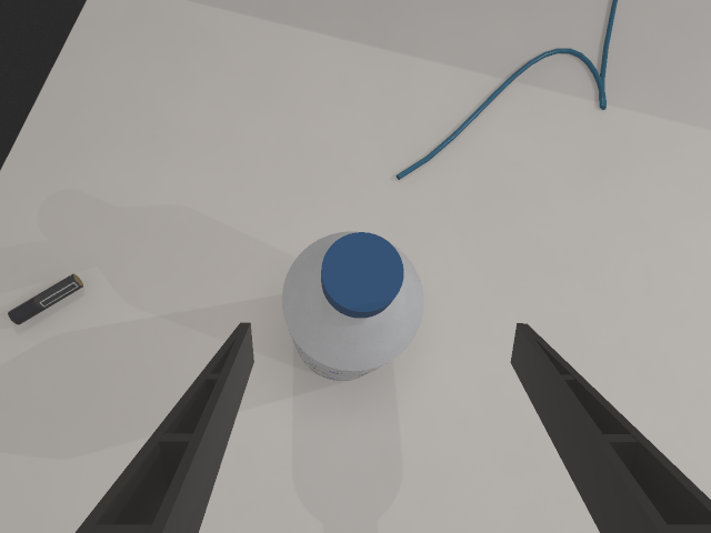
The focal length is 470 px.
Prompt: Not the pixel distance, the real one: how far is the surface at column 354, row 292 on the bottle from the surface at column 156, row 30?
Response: 32.4 centimetres.

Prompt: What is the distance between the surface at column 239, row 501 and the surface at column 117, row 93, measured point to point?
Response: 30.2 centimetres.

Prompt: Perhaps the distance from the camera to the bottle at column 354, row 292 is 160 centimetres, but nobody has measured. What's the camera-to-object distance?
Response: 16.7 centimetres.

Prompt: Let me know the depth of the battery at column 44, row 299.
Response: 29.7 centimetres.

